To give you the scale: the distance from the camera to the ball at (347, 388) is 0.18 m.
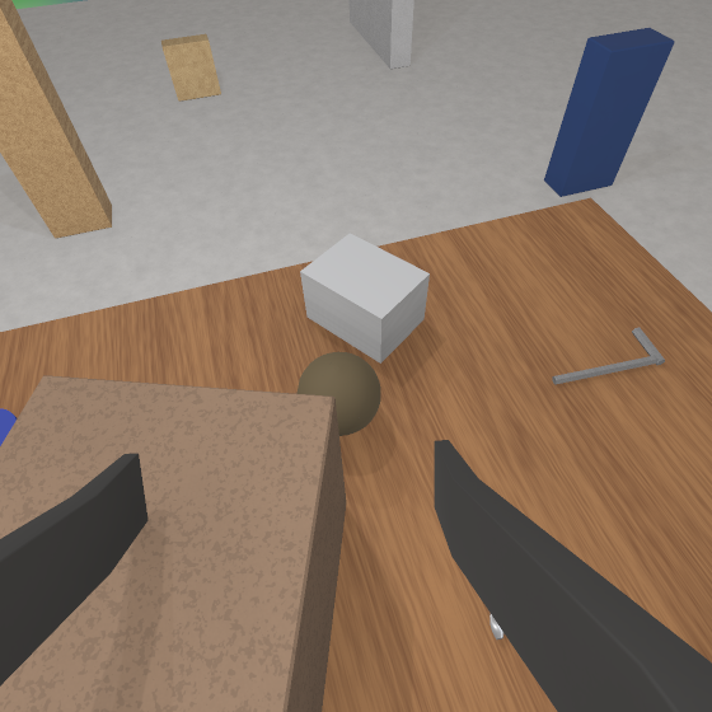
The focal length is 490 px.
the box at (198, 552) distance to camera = 0.103 m
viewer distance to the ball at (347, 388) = 0.18 m
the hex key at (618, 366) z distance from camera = 0.218 m
